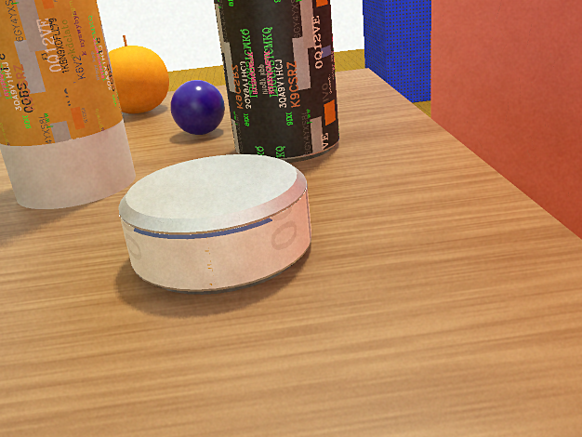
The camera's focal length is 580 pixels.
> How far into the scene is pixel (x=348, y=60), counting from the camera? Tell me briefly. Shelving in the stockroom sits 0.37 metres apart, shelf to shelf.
About 4.398 metres from the camera.
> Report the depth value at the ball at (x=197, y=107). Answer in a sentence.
It's about 0.437 metres away.
